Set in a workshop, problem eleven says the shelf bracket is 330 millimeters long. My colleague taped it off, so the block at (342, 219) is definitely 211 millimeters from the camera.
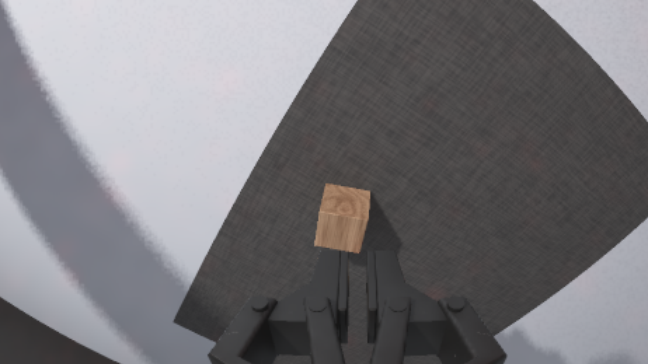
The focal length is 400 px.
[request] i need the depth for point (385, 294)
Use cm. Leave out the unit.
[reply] 9
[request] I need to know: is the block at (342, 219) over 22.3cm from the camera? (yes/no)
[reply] No.
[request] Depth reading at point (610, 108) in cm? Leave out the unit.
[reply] 17.6
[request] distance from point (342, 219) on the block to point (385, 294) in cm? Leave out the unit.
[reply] 12.1
